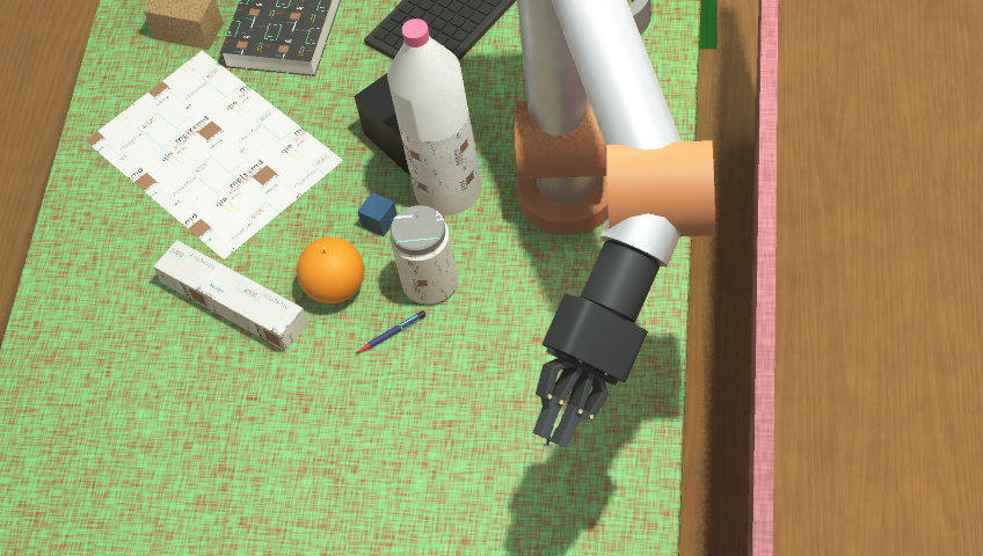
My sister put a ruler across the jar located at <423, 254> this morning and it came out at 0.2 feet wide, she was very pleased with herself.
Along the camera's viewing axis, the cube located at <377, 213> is 6.5 feet out.
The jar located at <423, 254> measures 0.2 feet across.
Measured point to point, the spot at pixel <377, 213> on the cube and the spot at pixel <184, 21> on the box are 1.2 feet apart.
